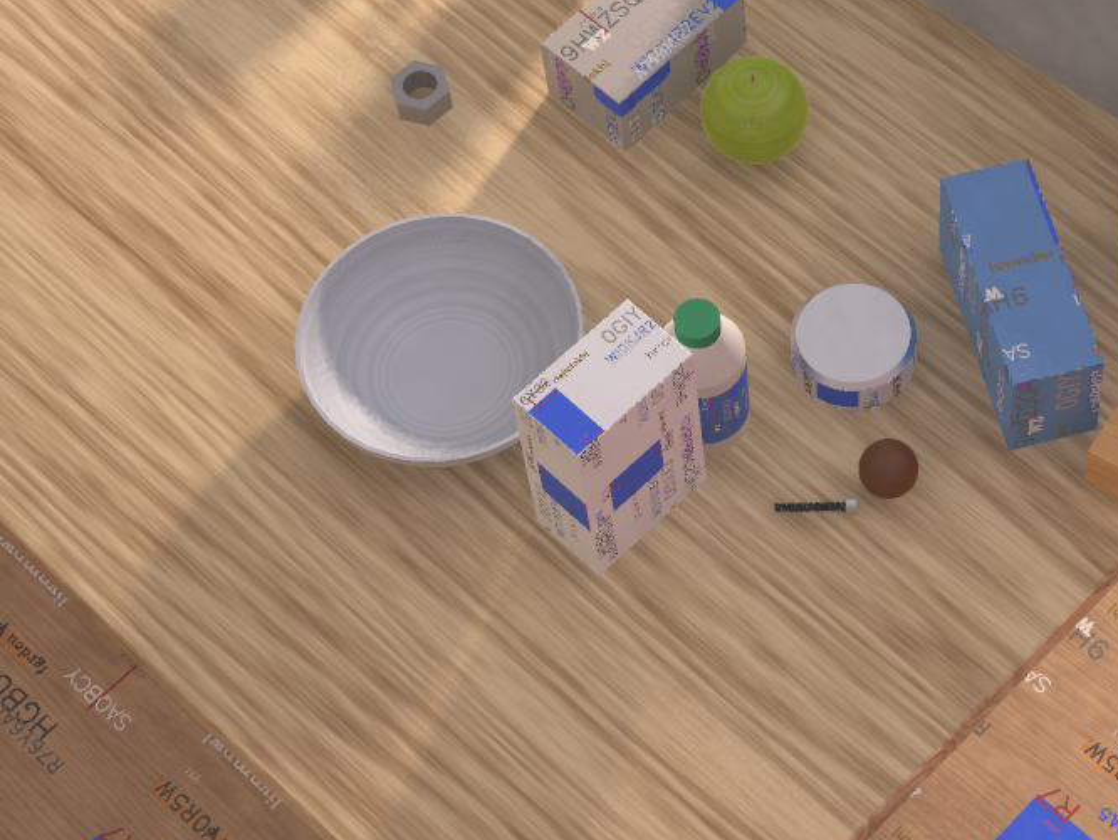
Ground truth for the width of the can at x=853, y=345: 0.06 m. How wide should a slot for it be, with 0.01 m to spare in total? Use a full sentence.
Going by the figure you gave, it's 0.07 m.
